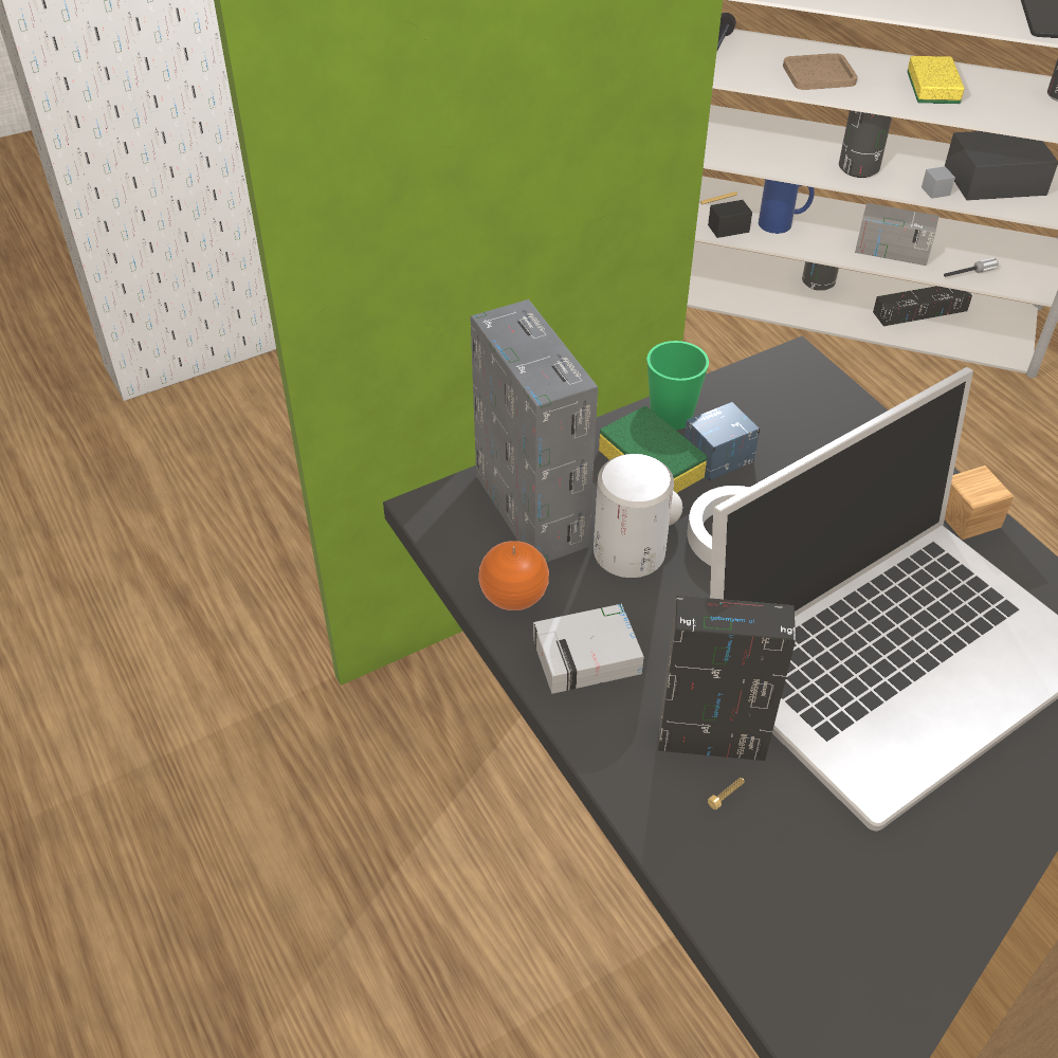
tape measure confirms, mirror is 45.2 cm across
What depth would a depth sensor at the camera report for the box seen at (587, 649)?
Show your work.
Actual size: about 9.4 cm
Edges: (539, 658), (635, 637)
Apparent size = sqrt((635 - 539)^2 + (658 - 637)^2) = 98 px
Focal length: about 1270 px
Depth = focal length * actual size / apparent size = 1270 * 9.4 / 98 = 121.8 cm
